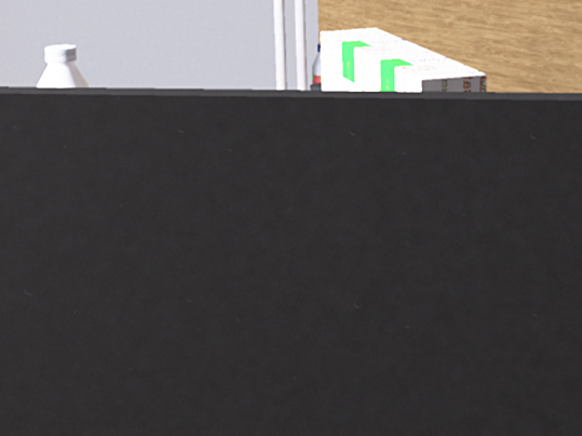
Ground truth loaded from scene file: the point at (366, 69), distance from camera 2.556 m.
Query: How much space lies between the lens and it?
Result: 2.556 m.
